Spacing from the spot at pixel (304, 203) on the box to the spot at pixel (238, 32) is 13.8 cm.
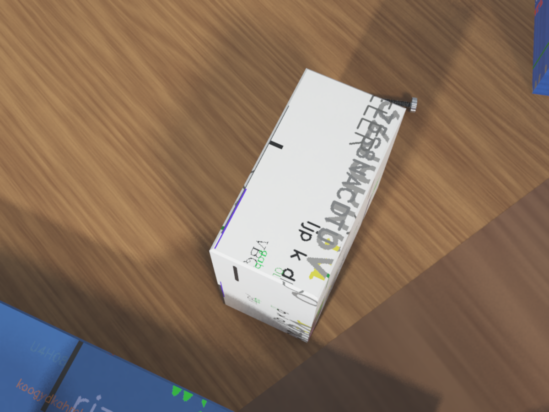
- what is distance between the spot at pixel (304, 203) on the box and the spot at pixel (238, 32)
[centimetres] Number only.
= 13.8
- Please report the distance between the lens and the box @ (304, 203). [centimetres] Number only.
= 22.8
